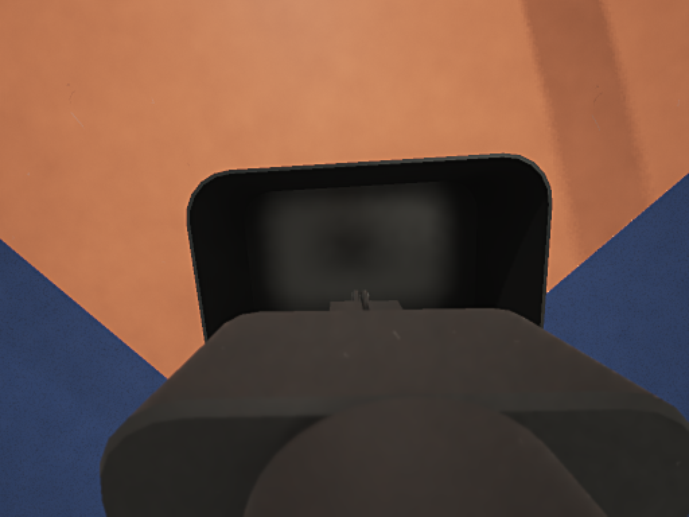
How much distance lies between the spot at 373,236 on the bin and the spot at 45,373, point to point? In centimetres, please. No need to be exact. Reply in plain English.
Around 158 cm, point to point.
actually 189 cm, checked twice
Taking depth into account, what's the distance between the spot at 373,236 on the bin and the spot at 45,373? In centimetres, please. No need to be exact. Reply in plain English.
Using the given value, 189 cm.
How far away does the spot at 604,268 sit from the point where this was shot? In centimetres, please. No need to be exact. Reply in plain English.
Depth: 109 cm.
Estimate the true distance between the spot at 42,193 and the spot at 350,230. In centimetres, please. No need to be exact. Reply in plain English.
36 cm
